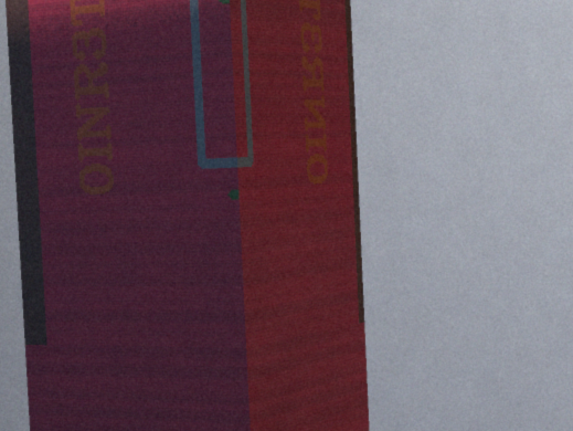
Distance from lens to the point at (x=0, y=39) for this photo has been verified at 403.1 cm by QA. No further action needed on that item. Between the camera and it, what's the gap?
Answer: 403.1 cm
